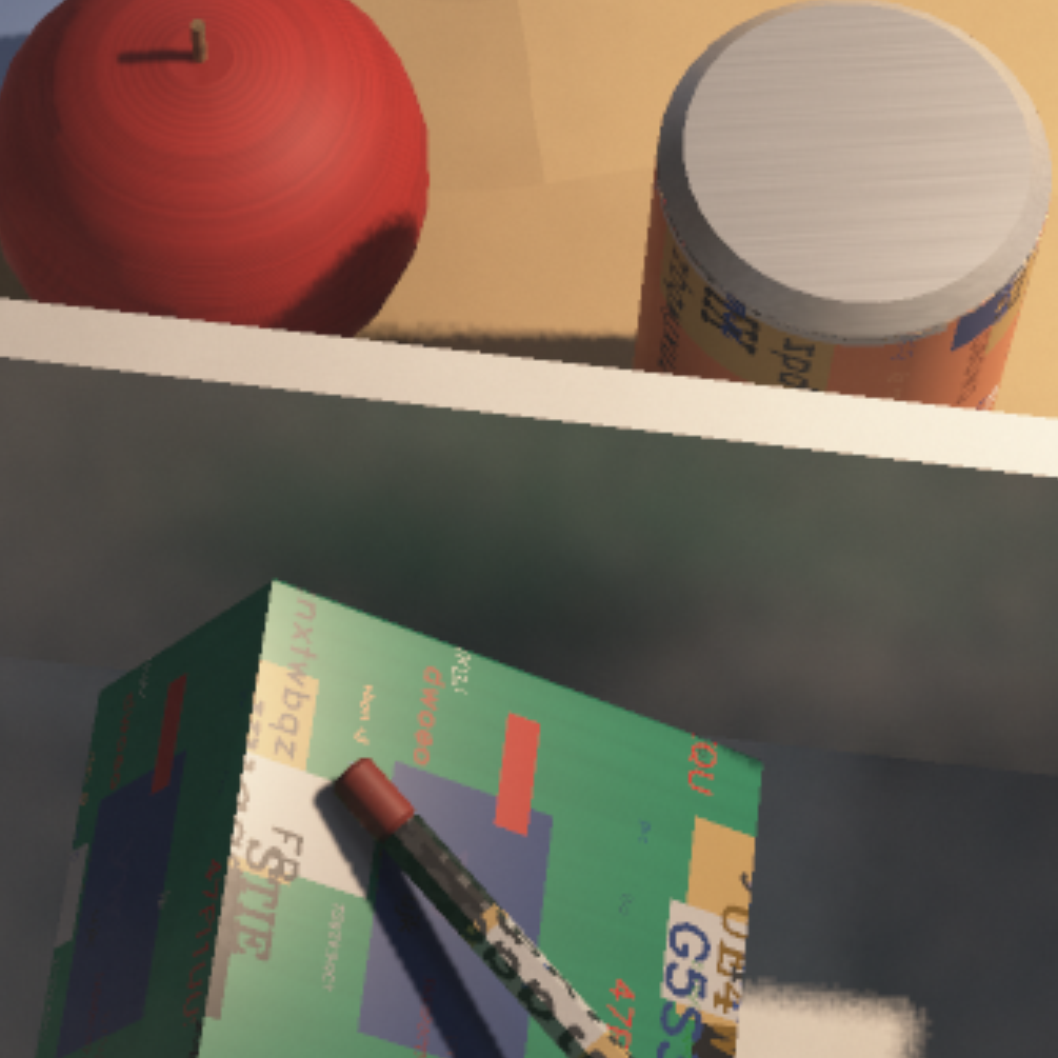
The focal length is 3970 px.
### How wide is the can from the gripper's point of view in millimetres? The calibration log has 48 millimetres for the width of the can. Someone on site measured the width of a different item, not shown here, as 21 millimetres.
48 millimetres

